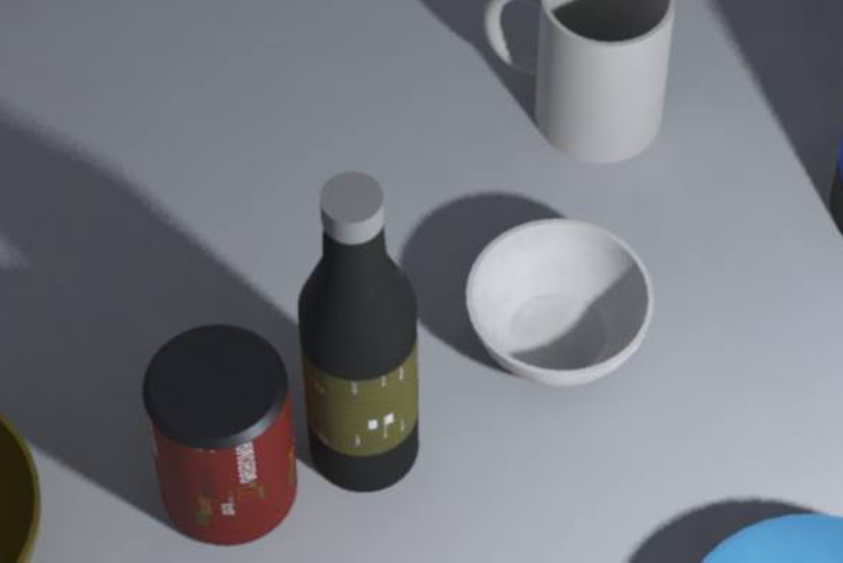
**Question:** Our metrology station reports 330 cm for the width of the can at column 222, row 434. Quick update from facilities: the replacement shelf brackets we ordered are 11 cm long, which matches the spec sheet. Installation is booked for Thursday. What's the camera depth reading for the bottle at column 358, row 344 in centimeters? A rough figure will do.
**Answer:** 118 cm.

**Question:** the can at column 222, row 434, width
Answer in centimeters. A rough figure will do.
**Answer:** I think there's been a mix-up: it looks like 7 cm, not 330 cm.

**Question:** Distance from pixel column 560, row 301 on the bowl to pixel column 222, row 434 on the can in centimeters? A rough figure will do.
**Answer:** 25 cm.

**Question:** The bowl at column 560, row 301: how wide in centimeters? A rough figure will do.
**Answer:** 10 cm.

